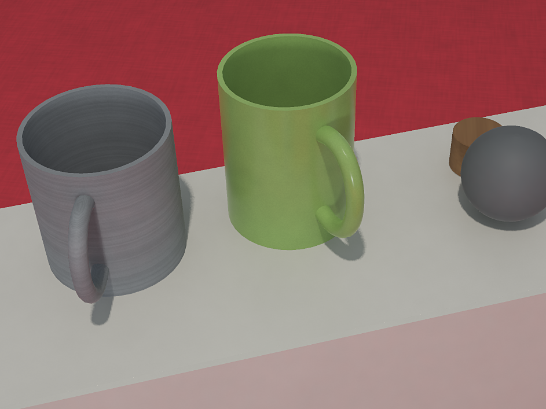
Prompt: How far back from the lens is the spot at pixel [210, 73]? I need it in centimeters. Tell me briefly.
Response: Roughly 144.2 cm.

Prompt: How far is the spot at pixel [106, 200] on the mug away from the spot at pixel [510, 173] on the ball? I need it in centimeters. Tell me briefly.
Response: About 22.5 cm, straight-line.

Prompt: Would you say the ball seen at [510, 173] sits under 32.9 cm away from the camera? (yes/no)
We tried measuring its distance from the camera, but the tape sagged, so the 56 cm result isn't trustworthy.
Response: no

